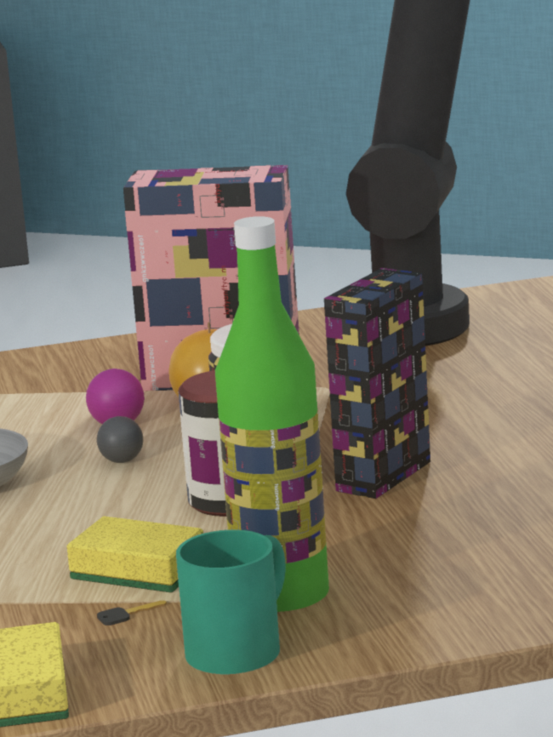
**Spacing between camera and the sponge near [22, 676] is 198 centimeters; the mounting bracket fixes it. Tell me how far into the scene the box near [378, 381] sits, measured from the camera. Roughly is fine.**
Around 239 centimeters

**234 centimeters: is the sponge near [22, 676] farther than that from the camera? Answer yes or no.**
No

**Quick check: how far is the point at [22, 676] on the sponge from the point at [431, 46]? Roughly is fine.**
Around 115 centimeters

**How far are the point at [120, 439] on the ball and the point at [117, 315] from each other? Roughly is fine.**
Around 357 centimeters

